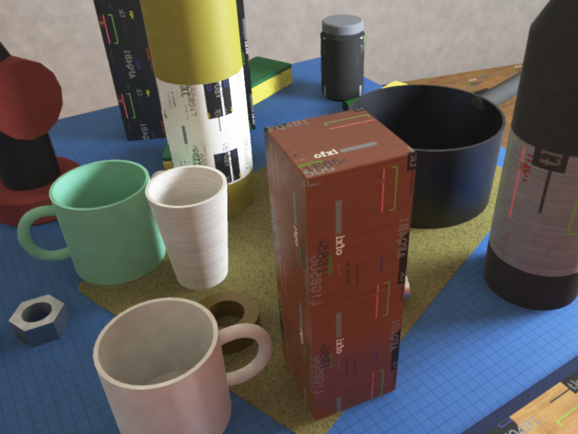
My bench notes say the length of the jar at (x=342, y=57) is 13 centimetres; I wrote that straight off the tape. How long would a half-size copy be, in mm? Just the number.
65
